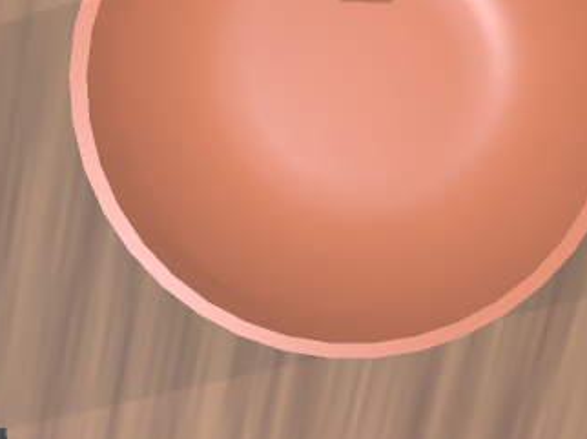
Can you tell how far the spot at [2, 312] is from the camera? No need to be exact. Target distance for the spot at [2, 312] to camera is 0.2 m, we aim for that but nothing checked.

0.24 m

